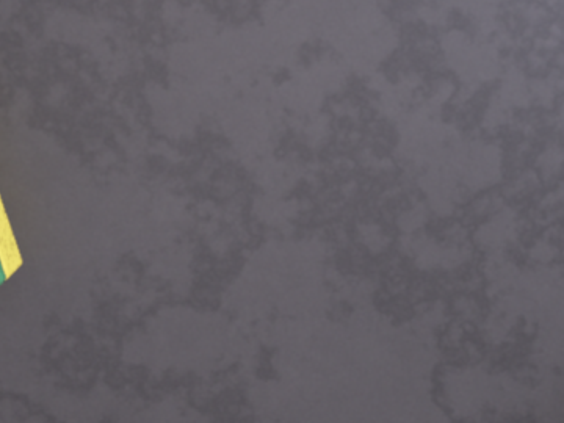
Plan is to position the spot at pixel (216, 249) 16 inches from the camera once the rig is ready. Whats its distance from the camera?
approx. 14.9 inches
